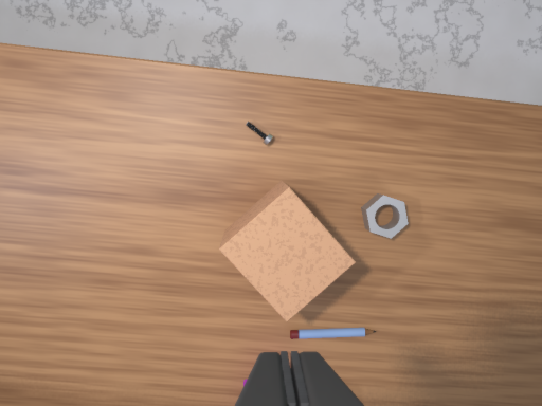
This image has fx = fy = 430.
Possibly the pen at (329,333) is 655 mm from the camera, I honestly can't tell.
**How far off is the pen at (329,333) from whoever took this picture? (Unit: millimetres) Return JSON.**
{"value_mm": 445}

